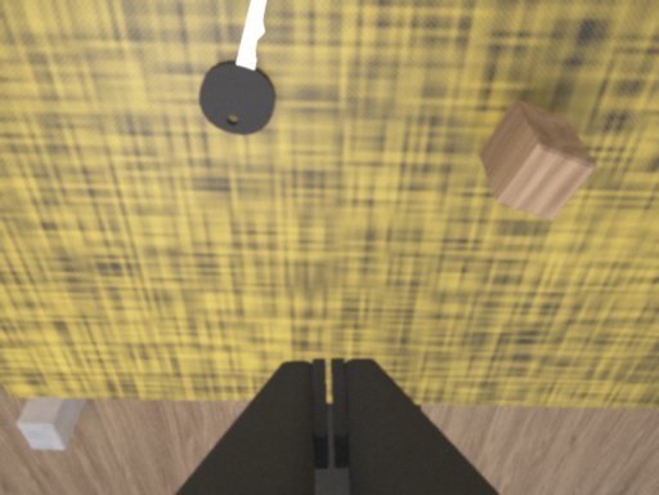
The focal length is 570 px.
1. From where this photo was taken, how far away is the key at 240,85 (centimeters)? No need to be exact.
Depth: 20 cm.
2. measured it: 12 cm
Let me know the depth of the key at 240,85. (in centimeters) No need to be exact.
Using the given value, 12 cm.
